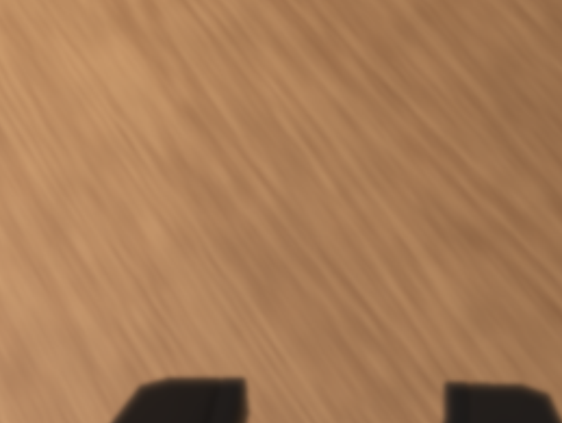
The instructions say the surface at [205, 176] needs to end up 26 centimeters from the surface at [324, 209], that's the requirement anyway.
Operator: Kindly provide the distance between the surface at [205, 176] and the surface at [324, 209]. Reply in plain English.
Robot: The segment joining the surface at [205, 176] and the surface at [324, 209] has a length of 3.3 centimeters.
